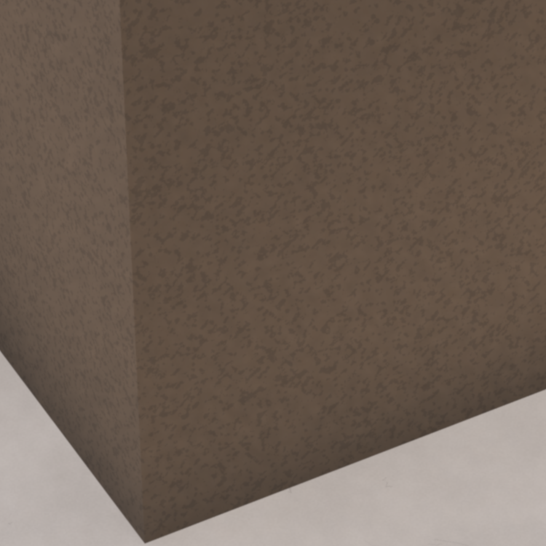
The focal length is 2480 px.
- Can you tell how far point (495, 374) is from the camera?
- approximately 880 mm
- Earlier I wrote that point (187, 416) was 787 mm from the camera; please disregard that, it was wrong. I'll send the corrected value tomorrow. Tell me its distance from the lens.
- approximately 813 mm
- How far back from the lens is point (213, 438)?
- approximately 825 mm
